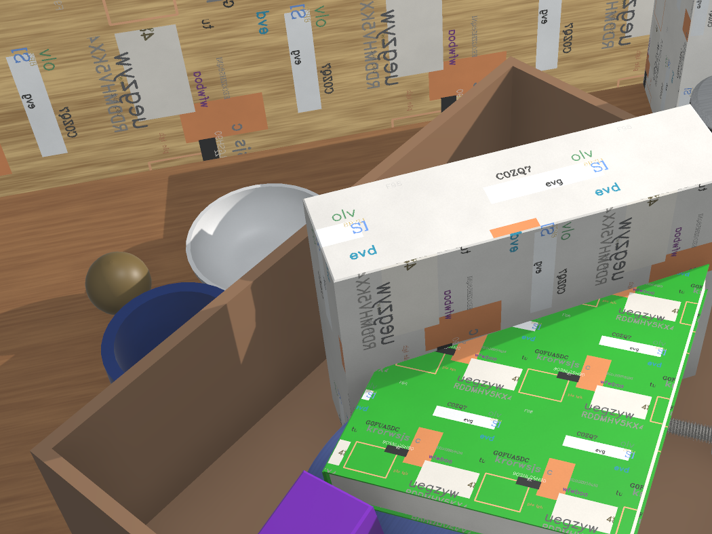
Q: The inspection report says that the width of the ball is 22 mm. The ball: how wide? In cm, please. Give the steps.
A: True span = 2.2 cm (from the question)
No estimate is needed, so the answer is 2.2 cm.
